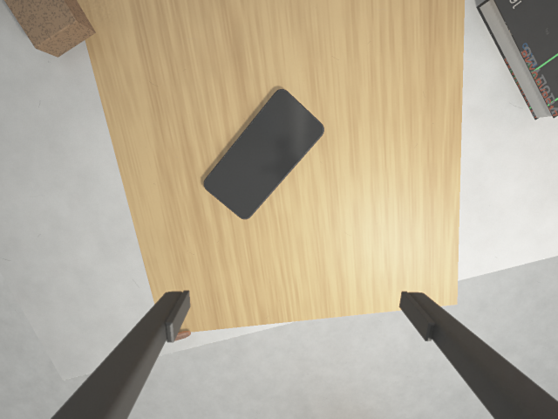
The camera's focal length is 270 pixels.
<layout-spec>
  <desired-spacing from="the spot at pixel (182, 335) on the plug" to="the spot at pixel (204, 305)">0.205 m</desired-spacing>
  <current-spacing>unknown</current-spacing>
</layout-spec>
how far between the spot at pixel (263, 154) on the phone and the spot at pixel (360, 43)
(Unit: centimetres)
15.9 cm.
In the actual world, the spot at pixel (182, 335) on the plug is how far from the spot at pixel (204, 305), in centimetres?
5.2 cm.
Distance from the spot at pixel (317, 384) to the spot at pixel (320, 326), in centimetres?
30.1 cm.
